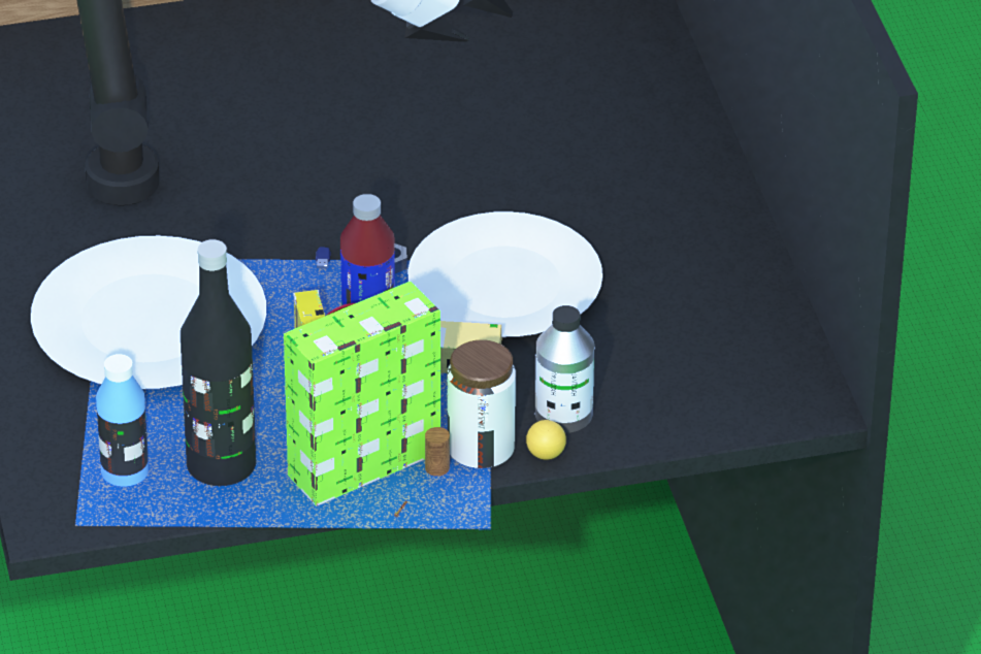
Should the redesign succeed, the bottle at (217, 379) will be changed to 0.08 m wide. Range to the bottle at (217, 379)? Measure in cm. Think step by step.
Physical size: about 7.4 cm
Edge pixels: (182, 364), (252, 361)
Apparent size = sqrt((252 - 182)^2 + (364 - 361)^2) = 70 px
Focal length: about 4510 px
Depth = focal length * physical size / apparent size = 4510 * 7.4 / 70 = 476.8 cm
